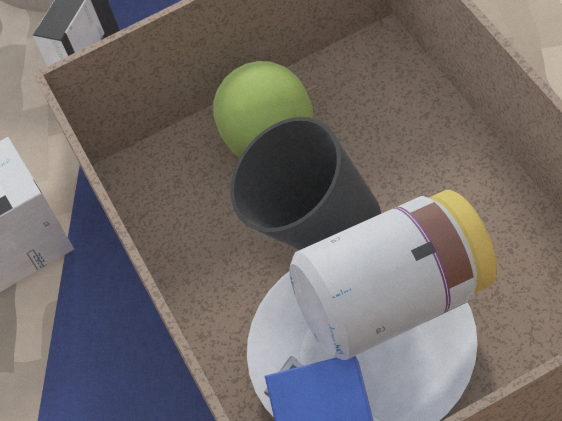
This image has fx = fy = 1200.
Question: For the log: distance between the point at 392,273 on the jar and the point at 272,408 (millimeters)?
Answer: 120 millimeters

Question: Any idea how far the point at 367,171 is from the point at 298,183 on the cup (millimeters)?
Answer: 85 millimeters

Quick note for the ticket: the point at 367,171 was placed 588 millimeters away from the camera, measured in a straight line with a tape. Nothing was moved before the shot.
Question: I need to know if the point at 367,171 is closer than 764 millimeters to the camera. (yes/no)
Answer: Yes

